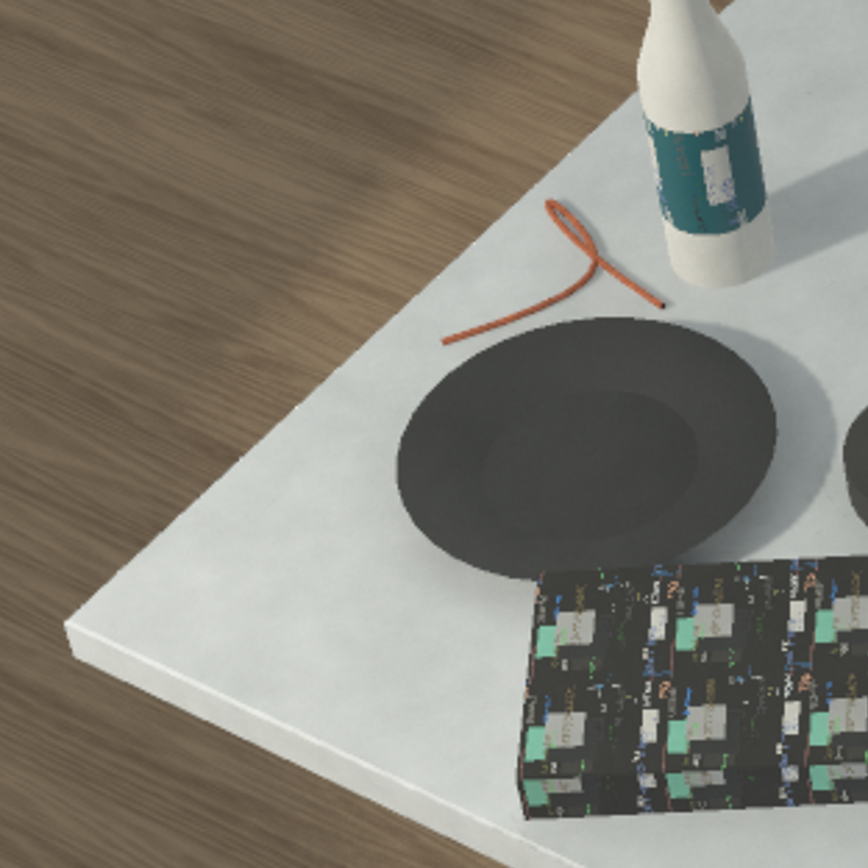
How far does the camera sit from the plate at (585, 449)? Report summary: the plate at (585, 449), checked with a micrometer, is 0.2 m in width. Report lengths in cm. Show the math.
Real span = 20.0 cm, as given
Edges: (395, 469), (773, 423)
Span in the image = √((773 - 395)² + (469 - 423)²) = 381 px
Focal length ≈ 4850 px
Depth = focal length · real span / span in the image = 4850 · 20.0 / 381 = 254.6 cm
